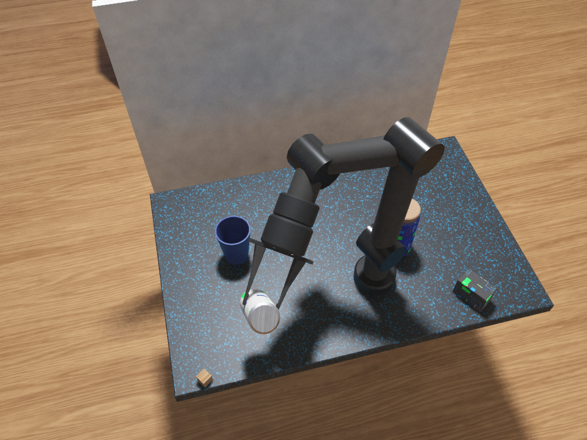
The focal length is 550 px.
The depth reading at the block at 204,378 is 105.8 cm.
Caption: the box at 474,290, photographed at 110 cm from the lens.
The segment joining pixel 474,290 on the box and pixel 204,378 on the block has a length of 55.2 cm.
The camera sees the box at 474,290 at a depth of 110 cm.
